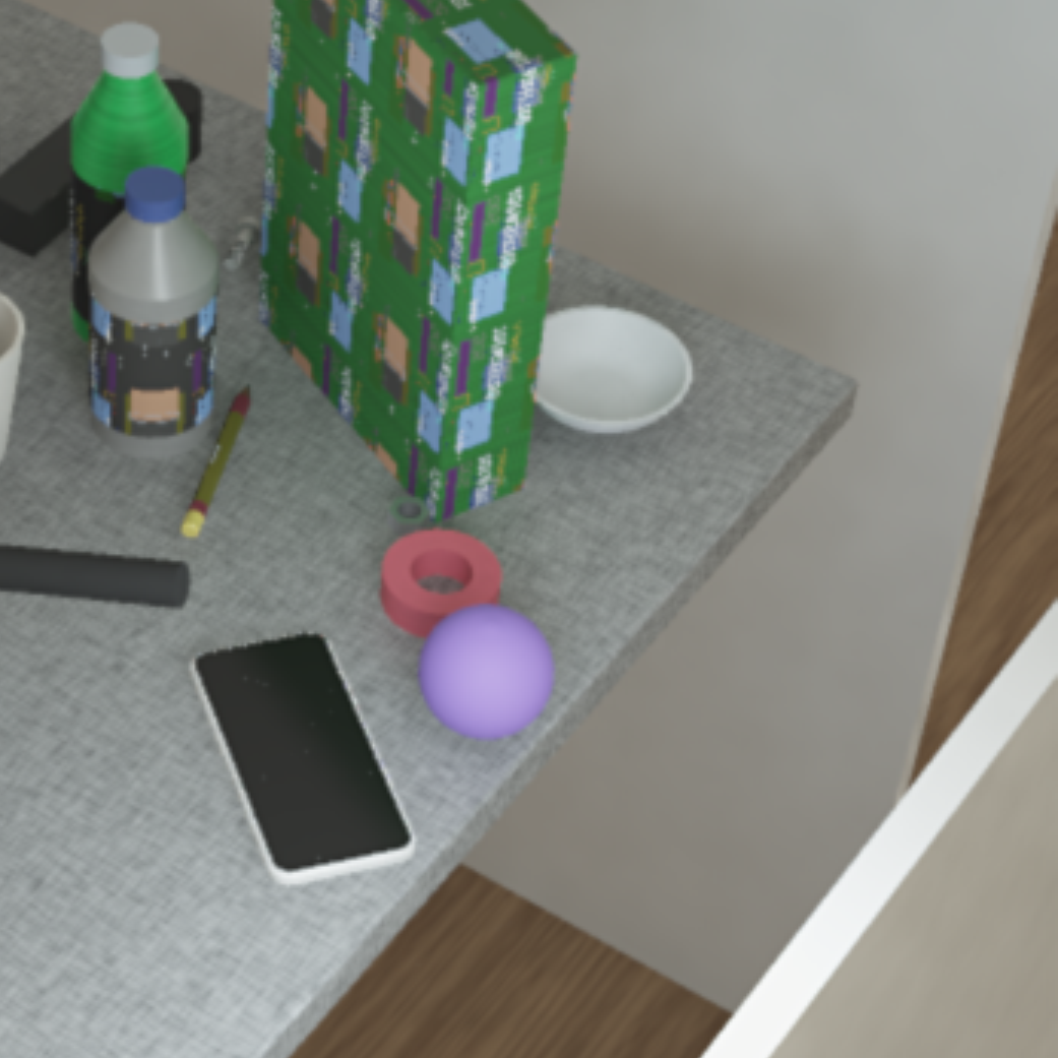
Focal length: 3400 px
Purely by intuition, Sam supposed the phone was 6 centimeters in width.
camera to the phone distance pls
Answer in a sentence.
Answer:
Measured from the camera, the phone is 166 centimeters away.
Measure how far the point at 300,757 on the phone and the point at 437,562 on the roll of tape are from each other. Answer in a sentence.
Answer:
A string stretched from the point at 300,757 on the phone to the point at 437,562 on the roll of tape would measure 15 centimeters.
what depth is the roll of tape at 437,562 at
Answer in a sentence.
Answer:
The depth of the roll of tape at 437,562 is 175 centimeters.
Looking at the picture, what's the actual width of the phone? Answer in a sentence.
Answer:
The width across the phone works out to 7 centimeters.
